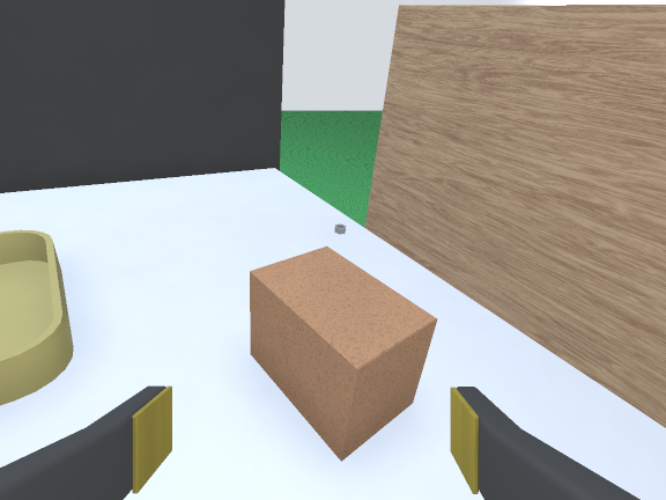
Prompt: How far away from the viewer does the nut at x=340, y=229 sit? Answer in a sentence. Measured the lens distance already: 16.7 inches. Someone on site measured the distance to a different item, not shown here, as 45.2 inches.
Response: Relative to the camera, the nut at x=340, y=229 sits at a depth of 16.7 inches.

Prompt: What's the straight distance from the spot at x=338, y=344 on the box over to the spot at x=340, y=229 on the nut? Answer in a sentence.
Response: The 3D distance between the spot at x=338, y=344 on the box and the spot at x=340, y=229 on the nut comes to 10.2 inches.

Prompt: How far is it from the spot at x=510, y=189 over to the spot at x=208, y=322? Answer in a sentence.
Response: The spot at x=510, y=189 and the spot at x=208, y=322 are 17.7 inches apart.

